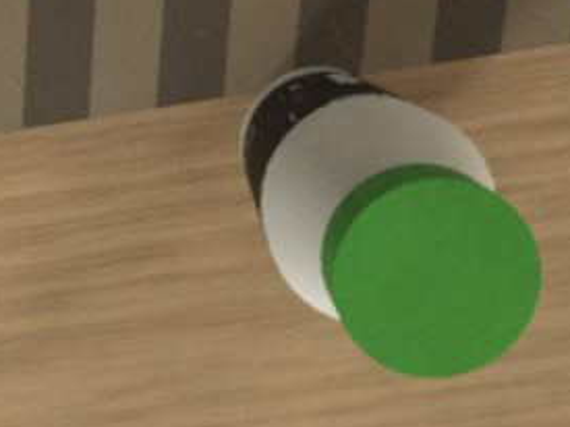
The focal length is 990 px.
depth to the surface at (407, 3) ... 27 cm
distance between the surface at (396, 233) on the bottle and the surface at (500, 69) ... 15 cm
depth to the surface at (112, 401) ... 29 cm
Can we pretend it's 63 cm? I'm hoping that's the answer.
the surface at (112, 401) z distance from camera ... 29 cm
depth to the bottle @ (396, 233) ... 15 cm
